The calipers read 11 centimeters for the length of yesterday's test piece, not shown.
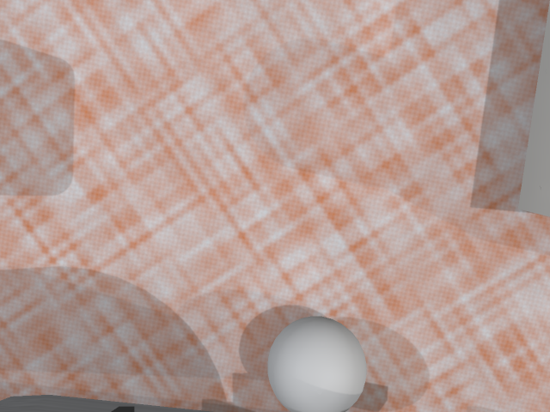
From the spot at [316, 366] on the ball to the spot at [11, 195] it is 10.2 centimeters.
